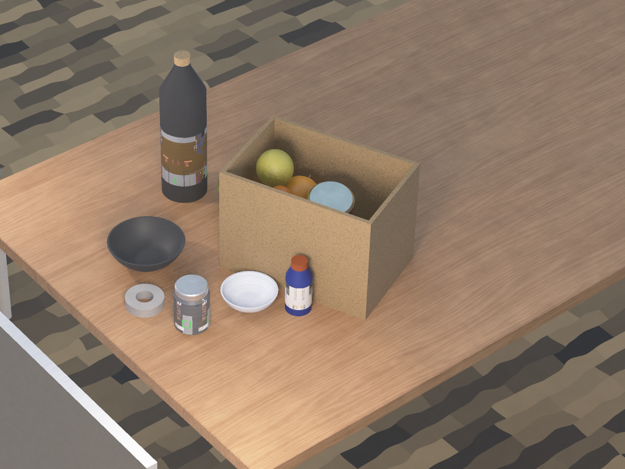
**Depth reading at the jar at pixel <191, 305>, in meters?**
Approximately 3.45m.

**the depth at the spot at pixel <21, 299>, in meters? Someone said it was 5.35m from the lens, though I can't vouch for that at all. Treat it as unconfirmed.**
I'd say 4.99m.

